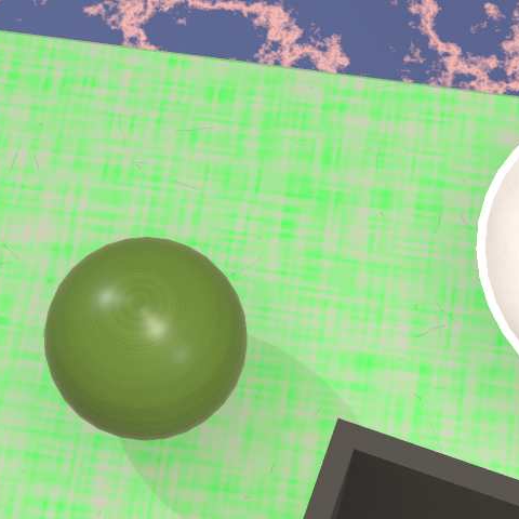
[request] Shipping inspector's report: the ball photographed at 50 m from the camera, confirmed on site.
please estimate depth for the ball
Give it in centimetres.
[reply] Roughly 50.2 cm. The 50 m figure must have the wrong number or unit.
